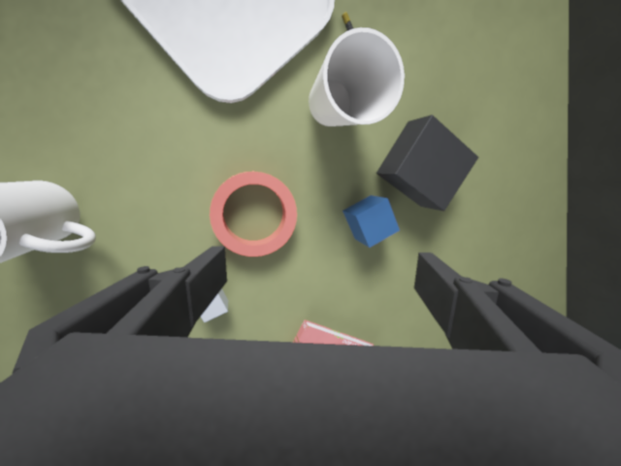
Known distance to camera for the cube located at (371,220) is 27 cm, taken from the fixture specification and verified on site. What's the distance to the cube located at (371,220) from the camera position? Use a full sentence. The distance between the lens and the cube located at (371,220) is 27 cm.
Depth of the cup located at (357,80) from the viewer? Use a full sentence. The camera is separated from the cup located at (357,80) by 24.8 cm.
